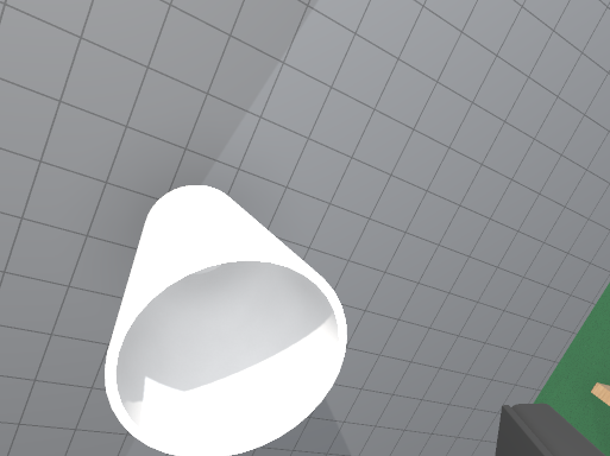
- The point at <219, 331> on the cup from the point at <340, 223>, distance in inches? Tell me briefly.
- Estimated: 3.9 inches.
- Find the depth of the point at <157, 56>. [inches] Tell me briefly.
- About 7.5 inches from the camera.
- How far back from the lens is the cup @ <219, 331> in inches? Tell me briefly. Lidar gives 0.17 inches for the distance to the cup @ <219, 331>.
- About 7.6 inches, going by the photo. Is 0.17 inches a typo?
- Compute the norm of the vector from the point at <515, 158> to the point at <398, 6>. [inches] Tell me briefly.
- 5.1 inches or so.
